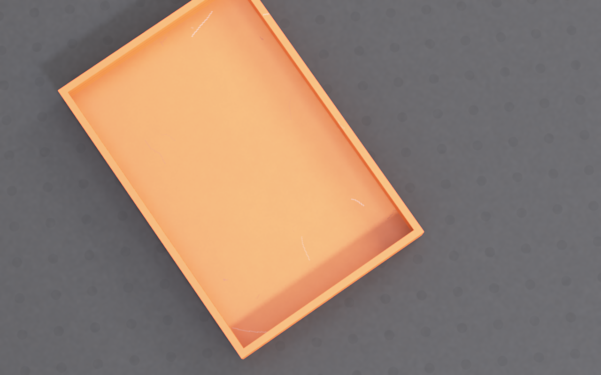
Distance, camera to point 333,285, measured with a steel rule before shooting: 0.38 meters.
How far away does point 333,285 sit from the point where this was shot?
0.38 meters
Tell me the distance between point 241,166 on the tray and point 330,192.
~0.024 meters
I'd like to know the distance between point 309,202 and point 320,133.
~0.018 meters
